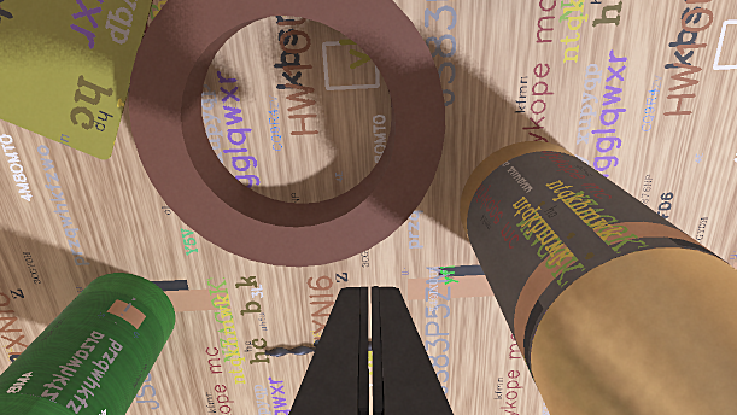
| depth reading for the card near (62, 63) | 0.182 meters. |
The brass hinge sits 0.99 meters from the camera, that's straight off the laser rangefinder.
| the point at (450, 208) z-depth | 0.209 meters. |
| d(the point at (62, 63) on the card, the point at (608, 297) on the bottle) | 0.2 meters. |
